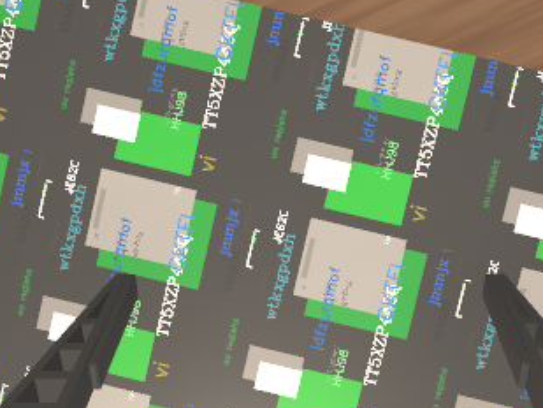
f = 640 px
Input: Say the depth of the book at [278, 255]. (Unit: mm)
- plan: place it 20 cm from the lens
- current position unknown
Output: About 197 millimeters
